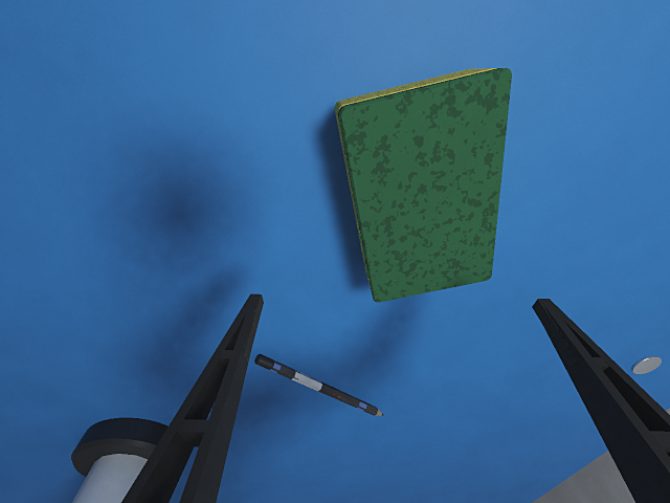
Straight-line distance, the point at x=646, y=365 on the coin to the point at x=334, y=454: 30.4 centimeters.
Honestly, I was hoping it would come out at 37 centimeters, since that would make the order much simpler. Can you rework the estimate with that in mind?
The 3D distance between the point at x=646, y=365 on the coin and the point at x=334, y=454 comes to 30.4 centimeters.
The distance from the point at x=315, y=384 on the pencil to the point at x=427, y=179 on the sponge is 18.5 centimeters.
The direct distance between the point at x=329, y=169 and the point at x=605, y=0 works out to 13.4 centimeters.
